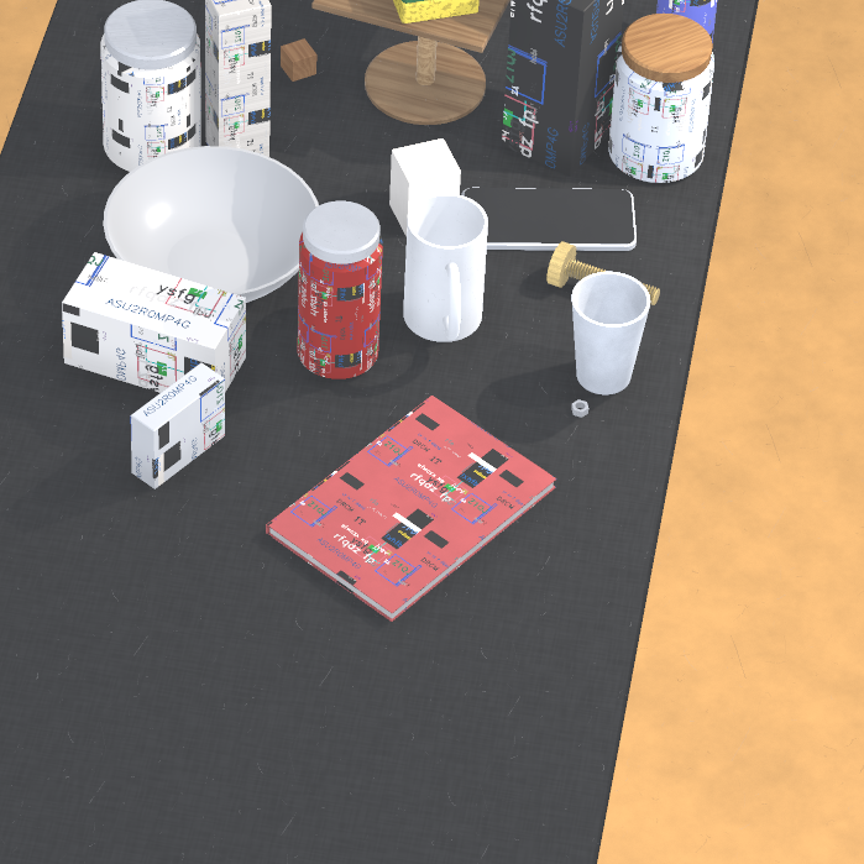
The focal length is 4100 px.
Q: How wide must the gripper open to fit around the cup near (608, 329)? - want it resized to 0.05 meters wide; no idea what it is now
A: 0.06 meters
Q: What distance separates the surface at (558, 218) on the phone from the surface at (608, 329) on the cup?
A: 0.23 meters
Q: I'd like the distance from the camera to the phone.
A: 3.59 meters
